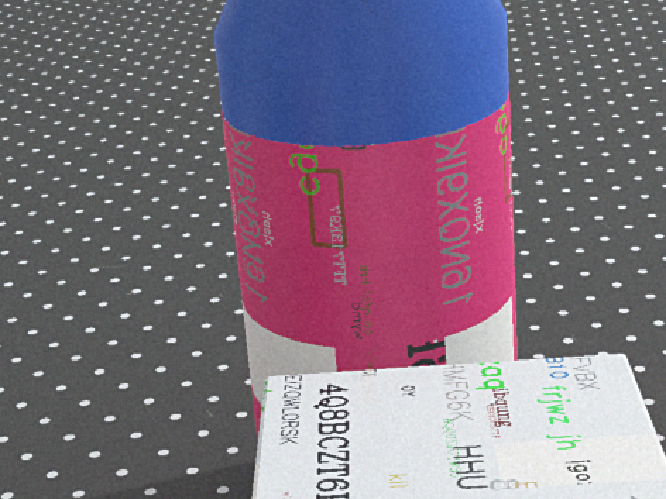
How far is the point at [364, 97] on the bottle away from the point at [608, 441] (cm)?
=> Around 8.1 centimeters.
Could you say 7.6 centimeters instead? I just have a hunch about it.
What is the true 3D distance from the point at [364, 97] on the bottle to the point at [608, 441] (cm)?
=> Around 8.1 centimeters.
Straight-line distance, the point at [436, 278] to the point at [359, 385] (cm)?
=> Around 4.4 centimeters.
